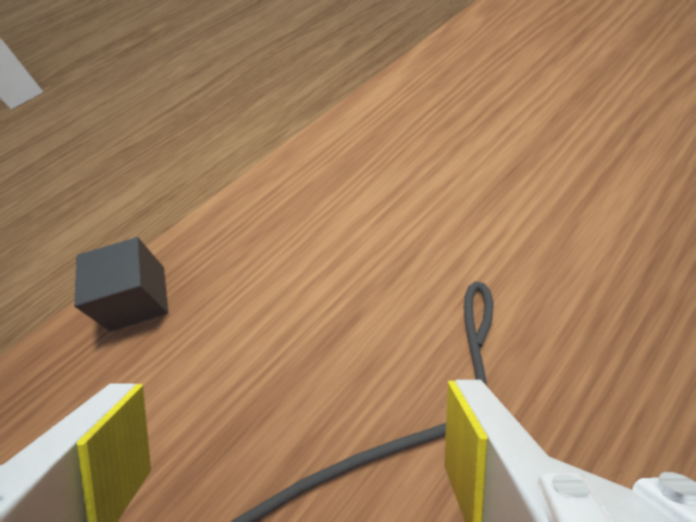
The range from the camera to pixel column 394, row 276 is 28.1 centimeters.
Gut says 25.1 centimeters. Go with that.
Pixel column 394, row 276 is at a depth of 28.1 centimeters.
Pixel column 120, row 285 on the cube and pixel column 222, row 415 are 9.9 centimeters apart.
